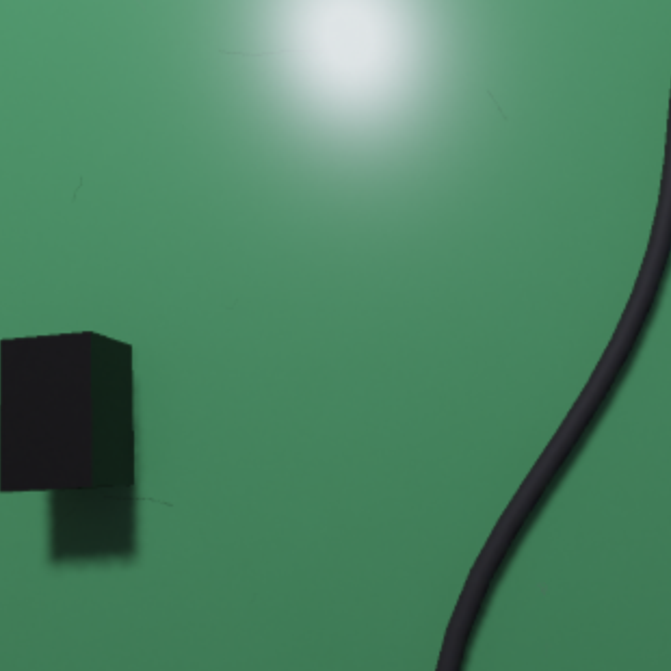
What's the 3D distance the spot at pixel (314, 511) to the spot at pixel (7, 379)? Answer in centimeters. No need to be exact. 8 cm.
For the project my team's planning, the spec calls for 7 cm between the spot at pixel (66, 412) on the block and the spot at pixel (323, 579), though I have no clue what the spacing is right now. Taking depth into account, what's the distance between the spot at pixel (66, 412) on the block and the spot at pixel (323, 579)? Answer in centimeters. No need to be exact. 8 cm.
